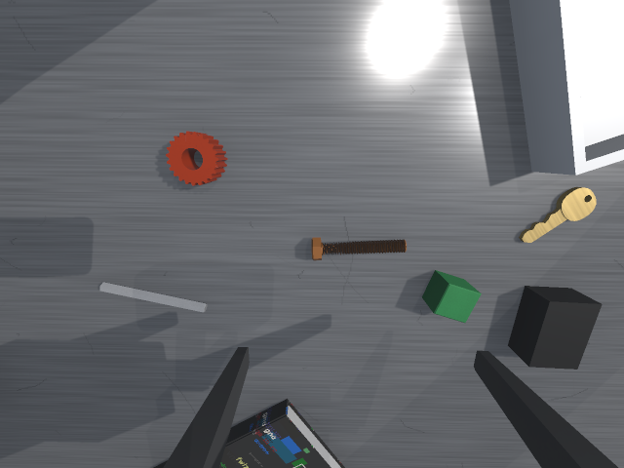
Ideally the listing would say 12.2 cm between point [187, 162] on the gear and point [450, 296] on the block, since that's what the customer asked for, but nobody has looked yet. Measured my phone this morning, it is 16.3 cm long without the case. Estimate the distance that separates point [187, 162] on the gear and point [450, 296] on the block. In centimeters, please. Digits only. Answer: 16.2
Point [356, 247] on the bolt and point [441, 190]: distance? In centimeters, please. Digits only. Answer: 5.9
